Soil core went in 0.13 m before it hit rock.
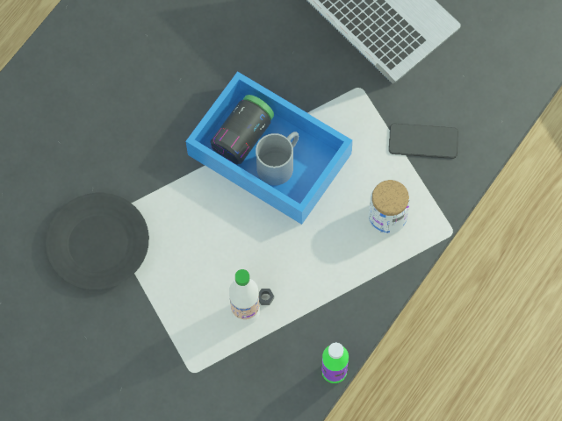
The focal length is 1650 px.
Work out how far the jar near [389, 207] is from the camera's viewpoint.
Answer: Roughly 3.45 m from the viewpoint.
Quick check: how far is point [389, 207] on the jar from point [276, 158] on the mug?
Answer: roughly 0.31 m
